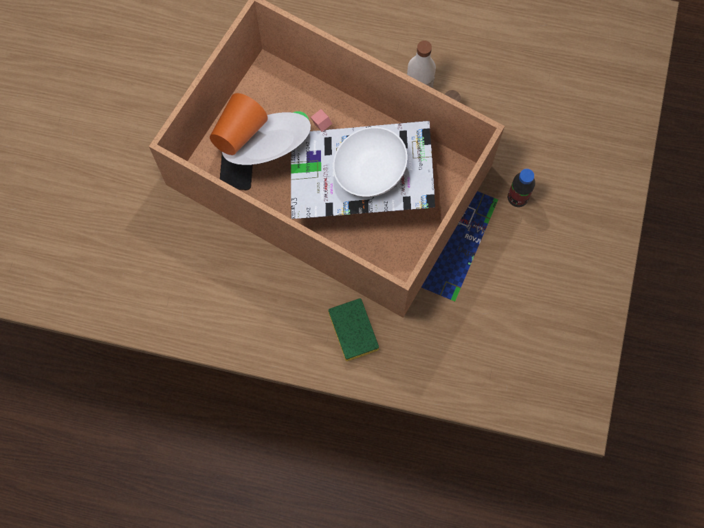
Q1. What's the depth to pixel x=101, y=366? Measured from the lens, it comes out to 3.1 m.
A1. 3.1 m

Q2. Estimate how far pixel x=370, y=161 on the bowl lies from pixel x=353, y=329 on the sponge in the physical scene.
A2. roughly 0.35 m

